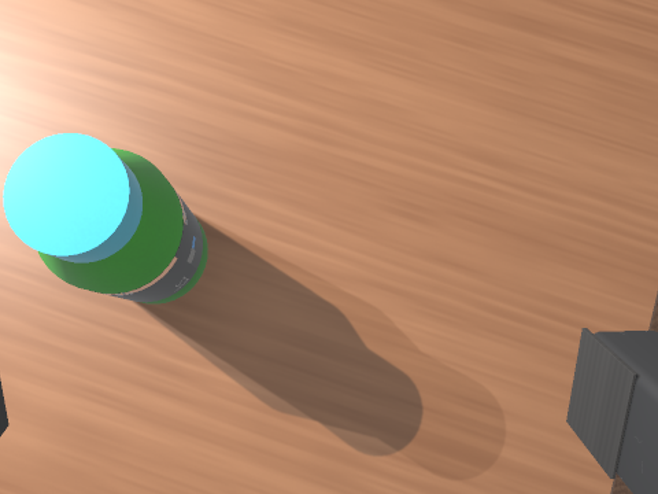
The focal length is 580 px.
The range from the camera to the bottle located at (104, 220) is 132mm.
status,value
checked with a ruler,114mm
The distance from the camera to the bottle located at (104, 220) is 114mm.
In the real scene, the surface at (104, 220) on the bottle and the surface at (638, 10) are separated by 209mm, point to point.
